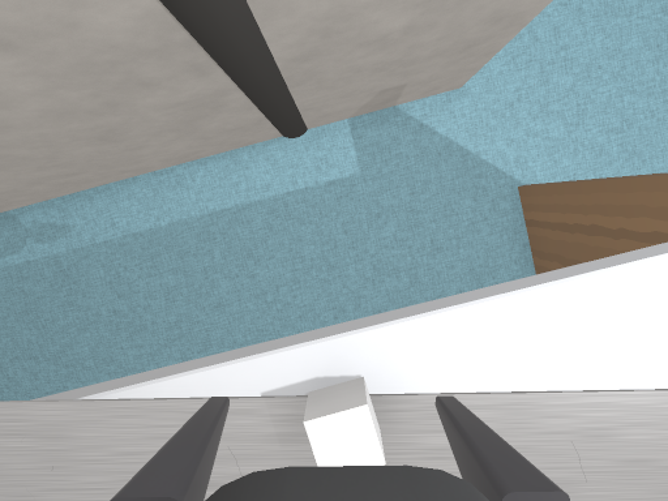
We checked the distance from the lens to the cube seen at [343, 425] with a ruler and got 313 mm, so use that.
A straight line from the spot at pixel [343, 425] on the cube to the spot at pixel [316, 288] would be 1042 mm long.
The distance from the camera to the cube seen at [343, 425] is 313 mm.
